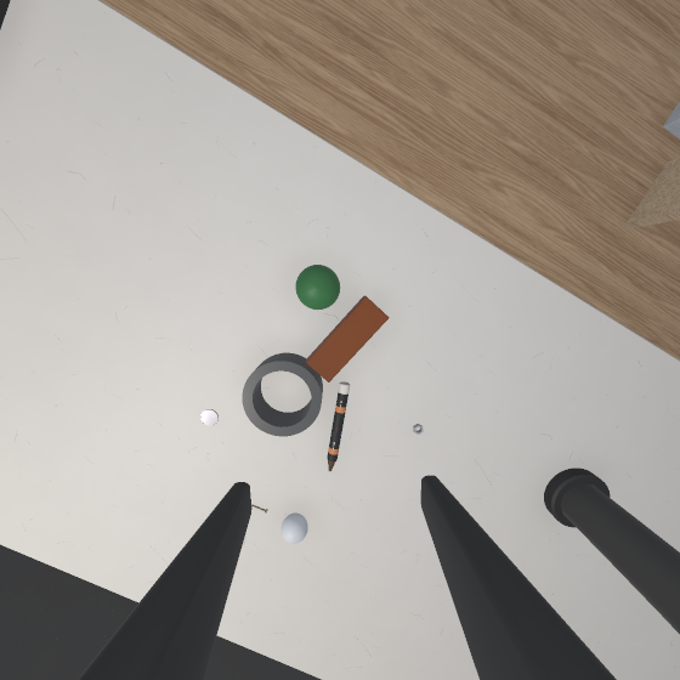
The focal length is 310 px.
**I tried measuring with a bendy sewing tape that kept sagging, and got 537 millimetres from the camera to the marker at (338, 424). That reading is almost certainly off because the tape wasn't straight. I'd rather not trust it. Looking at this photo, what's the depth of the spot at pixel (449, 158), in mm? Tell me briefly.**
1232 mm, roughly.

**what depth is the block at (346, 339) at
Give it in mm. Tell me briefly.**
Somewhere near 411 mm.

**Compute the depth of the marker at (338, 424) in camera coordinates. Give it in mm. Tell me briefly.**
The marker at (338, 424) sits about 448 mm away.

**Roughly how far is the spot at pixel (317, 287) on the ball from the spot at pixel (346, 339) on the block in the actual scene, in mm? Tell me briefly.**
Estimated: 81 mm.

